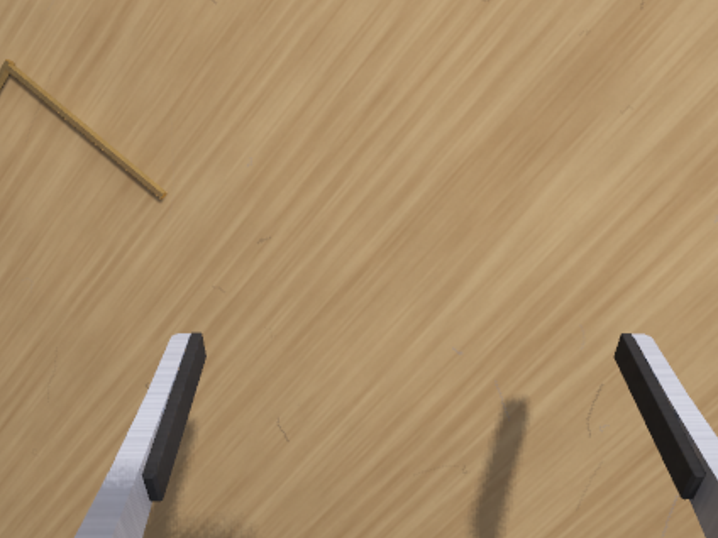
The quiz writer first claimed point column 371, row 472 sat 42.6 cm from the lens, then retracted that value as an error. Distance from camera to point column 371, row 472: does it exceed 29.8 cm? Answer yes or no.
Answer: No.
